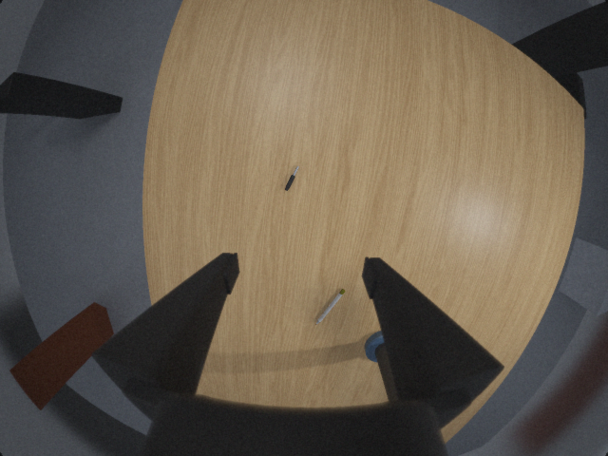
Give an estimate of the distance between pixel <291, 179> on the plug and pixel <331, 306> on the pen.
They're about 9.8 in apart.
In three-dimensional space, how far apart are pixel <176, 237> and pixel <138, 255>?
Roughly 53.6 in.
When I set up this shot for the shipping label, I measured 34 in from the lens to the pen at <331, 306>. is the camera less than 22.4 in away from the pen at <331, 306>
no
